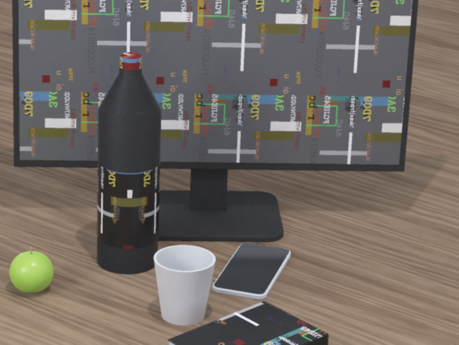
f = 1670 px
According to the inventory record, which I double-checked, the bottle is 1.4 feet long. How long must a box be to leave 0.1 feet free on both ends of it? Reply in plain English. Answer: Going by the figure you gave, it's 1.6 feet.
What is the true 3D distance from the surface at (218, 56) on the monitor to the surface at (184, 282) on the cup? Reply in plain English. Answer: Straight line: 1.8 feet.
